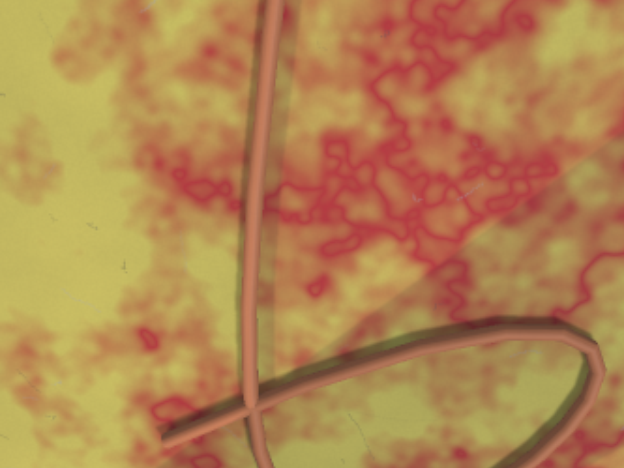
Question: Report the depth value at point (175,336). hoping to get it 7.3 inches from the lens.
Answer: about 9.8 inches

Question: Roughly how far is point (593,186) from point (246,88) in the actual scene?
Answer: about 3.5 inches

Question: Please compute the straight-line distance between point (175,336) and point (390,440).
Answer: about 2.7 inches

